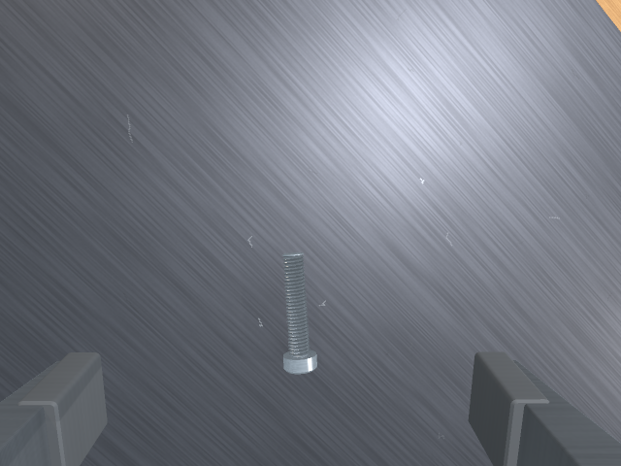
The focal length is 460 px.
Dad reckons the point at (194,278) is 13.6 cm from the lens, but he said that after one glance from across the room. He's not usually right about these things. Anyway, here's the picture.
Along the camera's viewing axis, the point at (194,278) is 17 cm out.
